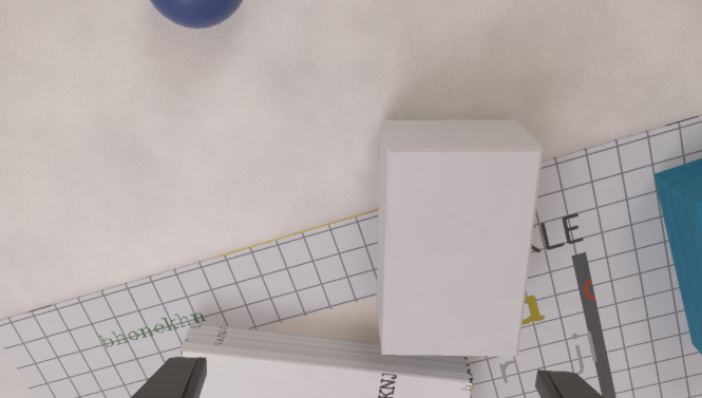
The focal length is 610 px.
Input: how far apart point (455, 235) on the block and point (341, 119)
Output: 7.2 cm
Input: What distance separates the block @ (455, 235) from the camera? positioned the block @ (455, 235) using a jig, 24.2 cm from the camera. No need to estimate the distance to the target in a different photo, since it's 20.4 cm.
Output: 24.2 cm
